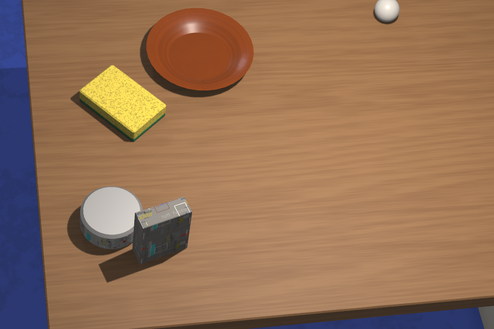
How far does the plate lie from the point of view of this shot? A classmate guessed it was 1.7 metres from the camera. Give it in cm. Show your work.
Real span ≈ 16.2 cm
Edge pixels: (146, 49), (253, 49)
Apparent span = 253 - 146 = 107 px
Focal length ≈ 1250 px
Depth = focal length * real span / apparent span = 1250 * 16.2 / 107 = 189.3 cm
